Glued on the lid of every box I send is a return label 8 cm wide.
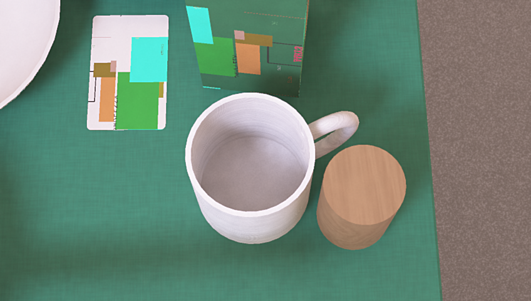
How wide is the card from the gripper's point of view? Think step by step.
Distance ≈ 60.3 cm
Opposite edges: (90, 71), (166, 73)
Apparent size = √((166 - 90)² + (73 - 71)²) = 76 px
Focal length ≈ 860 px
Actual size = distance × apparent size / focal length = 60.3 × 76 / 860 = 5.3 cm
